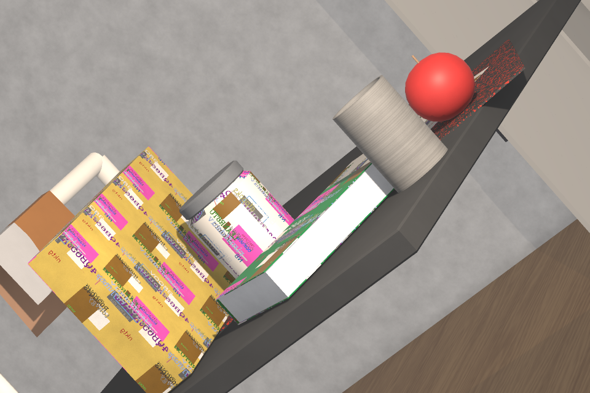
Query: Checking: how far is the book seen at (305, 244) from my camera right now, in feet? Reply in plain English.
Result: About 6.1 feet.
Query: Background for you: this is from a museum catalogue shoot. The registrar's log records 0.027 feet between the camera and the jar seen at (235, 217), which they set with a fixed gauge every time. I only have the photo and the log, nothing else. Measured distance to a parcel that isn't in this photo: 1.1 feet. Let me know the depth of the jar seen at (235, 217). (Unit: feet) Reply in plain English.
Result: About 6.6 feet, going by the photo. Is 0.027 feet a typo?
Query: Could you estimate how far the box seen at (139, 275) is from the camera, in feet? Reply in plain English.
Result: It's 6.4 feet away.
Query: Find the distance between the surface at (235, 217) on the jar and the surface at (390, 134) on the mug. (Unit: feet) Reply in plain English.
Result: 0.8 feet or so.
